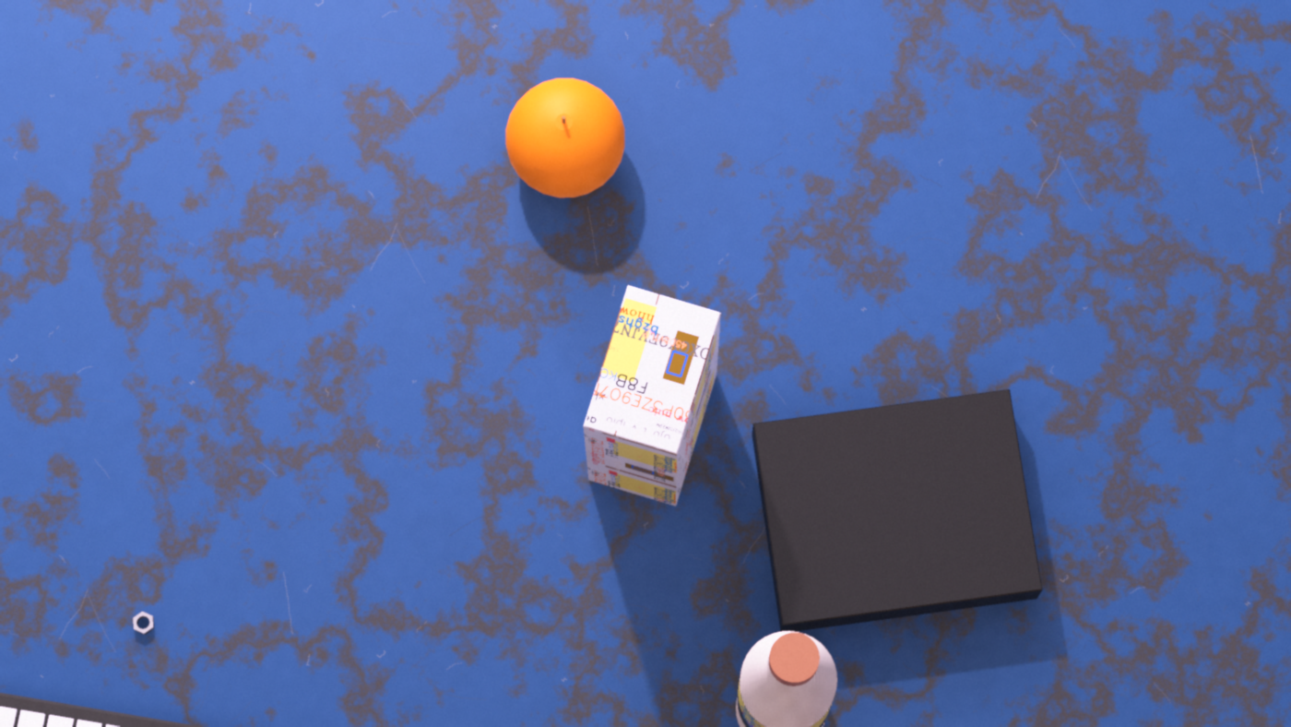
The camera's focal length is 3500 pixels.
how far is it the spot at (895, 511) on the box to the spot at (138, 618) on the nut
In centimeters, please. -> 51 centimetres
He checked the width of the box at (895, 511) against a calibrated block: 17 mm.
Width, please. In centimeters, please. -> About 17 centimetres, going by the photo. Is 17 mm a typo?
